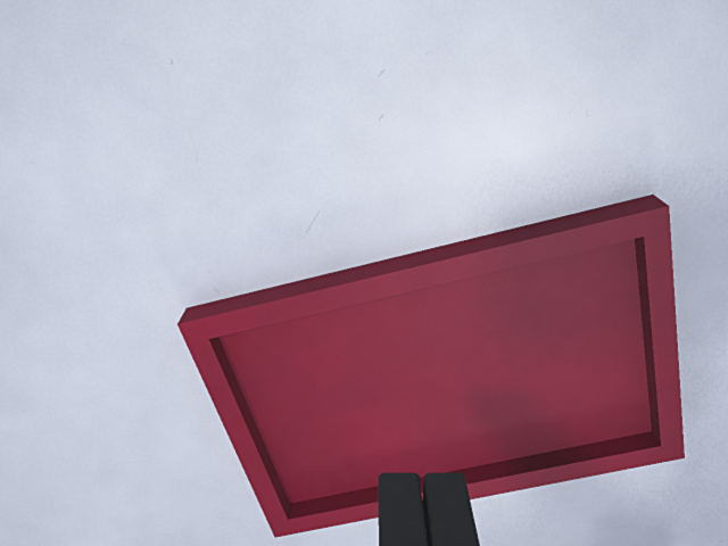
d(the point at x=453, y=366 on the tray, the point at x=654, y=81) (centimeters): 11
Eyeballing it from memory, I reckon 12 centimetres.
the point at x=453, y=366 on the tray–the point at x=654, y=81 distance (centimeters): 11
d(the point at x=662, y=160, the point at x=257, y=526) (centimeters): 20
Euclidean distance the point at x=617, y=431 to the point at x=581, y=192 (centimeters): 9
